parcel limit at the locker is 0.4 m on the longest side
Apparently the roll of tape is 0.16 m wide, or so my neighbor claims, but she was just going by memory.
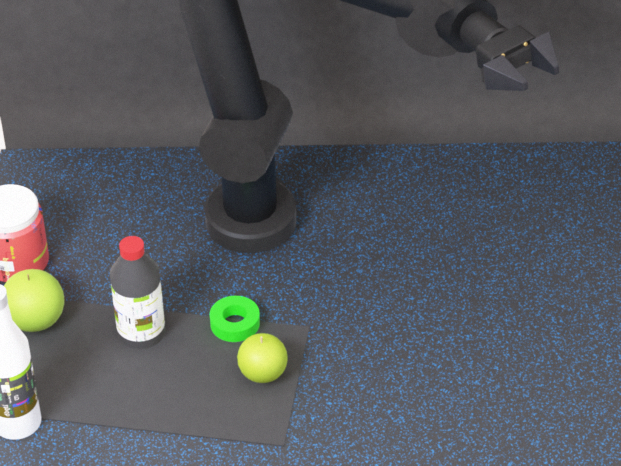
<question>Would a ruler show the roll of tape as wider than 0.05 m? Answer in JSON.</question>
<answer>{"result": true}</answer>
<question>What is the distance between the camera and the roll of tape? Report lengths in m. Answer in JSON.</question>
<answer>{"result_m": 2.54}</answer>
